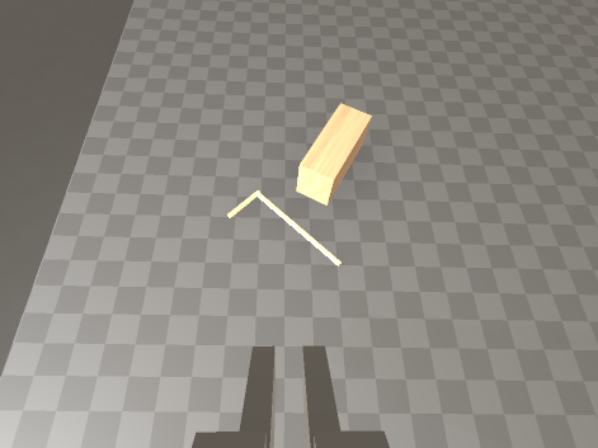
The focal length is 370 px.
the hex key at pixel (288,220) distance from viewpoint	229 mm
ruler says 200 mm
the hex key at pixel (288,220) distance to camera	200 mm
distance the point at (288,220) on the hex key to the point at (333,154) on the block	42 mm
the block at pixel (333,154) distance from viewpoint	196 mm
